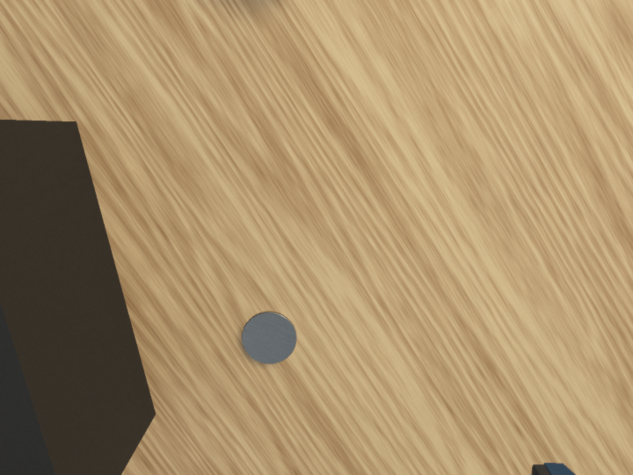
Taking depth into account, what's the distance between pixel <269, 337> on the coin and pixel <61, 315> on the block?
82 mm

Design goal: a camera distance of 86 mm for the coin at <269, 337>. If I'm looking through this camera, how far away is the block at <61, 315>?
172 mm

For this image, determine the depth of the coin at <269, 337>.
223 mm

